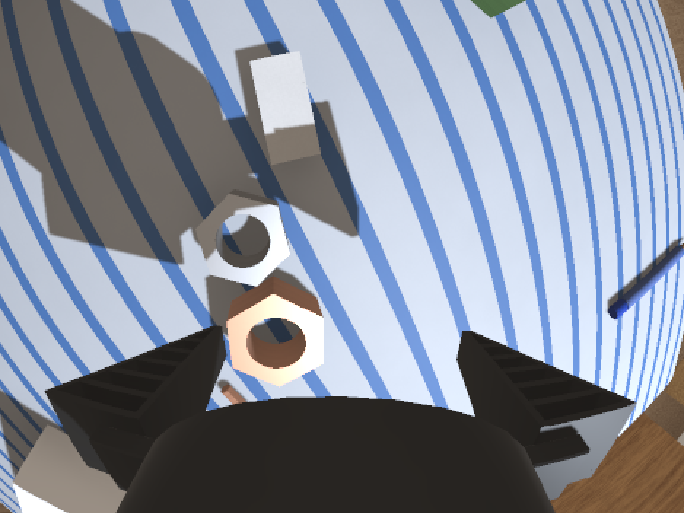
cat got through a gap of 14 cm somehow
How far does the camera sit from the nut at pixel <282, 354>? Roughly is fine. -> 15 cm.
